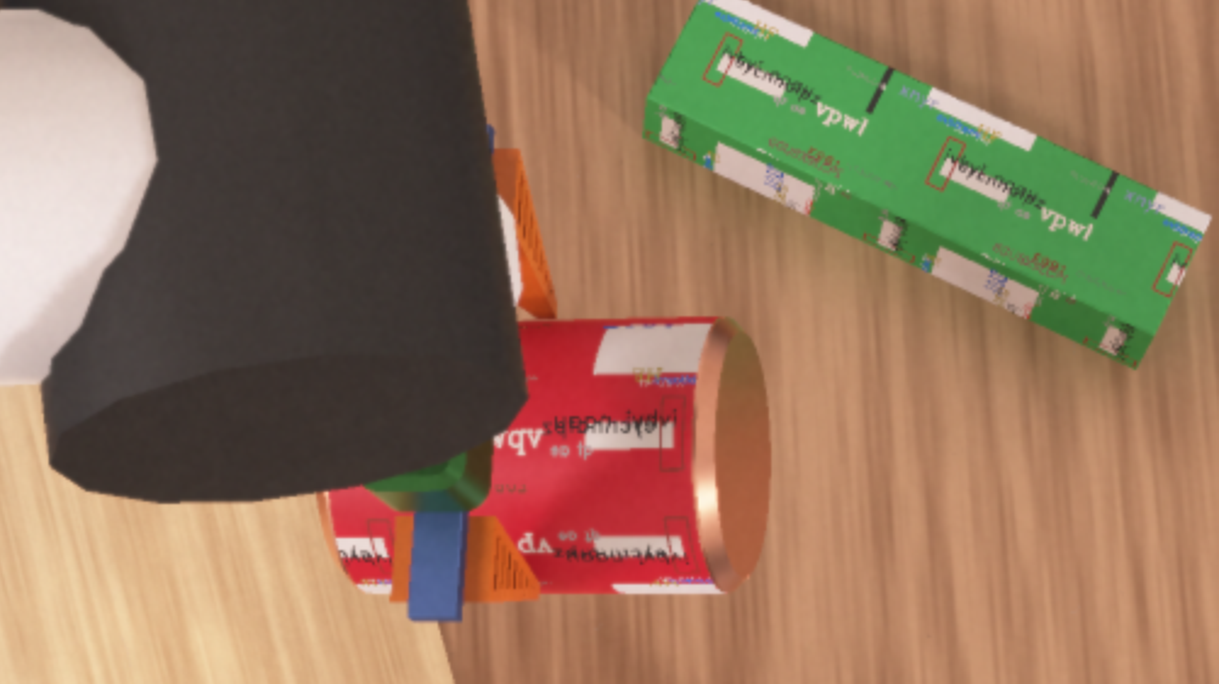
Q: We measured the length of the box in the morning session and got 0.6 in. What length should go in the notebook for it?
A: That 0.6 in doesn't fit this picture. I'd estimate 0.6ft.
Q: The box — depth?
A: 3.9ft.
